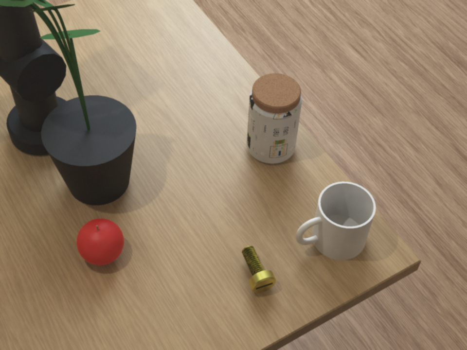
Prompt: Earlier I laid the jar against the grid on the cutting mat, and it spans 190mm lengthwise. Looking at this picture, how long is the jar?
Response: 190mm

